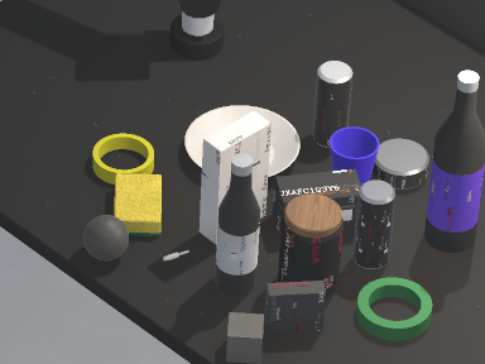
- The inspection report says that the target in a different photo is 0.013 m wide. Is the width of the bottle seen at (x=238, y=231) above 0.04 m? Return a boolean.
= True
